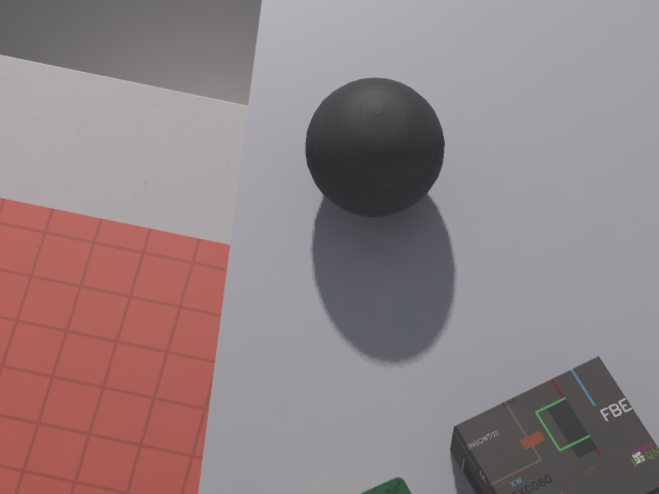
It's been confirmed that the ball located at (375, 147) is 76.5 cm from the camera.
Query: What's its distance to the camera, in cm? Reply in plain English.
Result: 76.5 cm, as you mentioned.
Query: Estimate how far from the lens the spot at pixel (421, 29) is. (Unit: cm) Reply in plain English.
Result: 84.2 cm from the camera.
